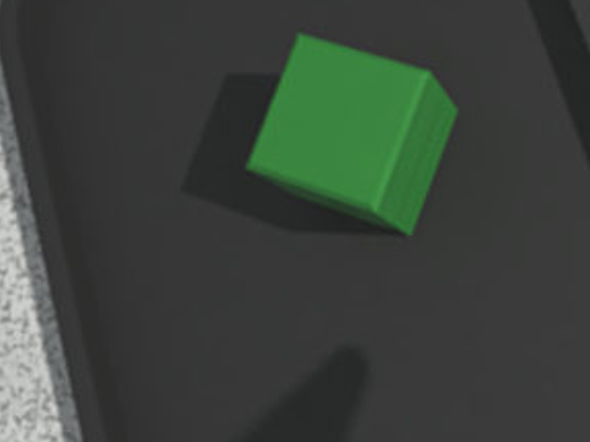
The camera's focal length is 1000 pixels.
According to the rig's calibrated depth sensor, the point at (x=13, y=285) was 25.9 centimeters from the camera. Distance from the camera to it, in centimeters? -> 25.9 centimeters
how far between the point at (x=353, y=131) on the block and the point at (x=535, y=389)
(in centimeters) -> about 6.6 centimeters
